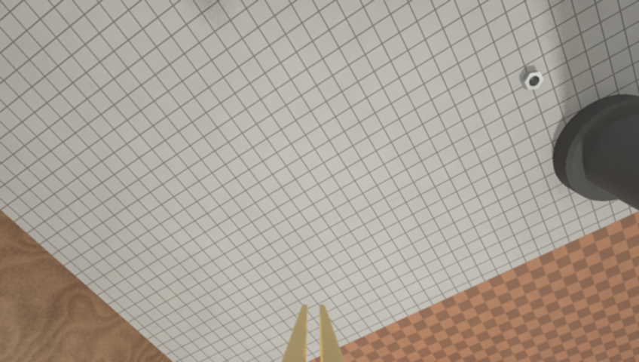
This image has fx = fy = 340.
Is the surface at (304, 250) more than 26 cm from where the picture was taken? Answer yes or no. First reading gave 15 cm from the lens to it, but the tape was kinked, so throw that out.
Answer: yes
